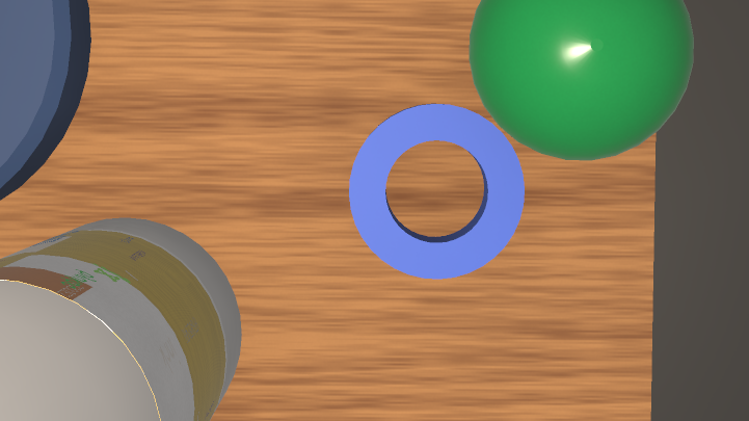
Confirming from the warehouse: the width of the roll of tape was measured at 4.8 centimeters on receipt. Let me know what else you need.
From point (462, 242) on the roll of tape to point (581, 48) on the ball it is 7.2 centimeters.
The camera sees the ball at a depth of 33.1 centimeters.
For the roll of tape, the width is 4.8 centimeters.
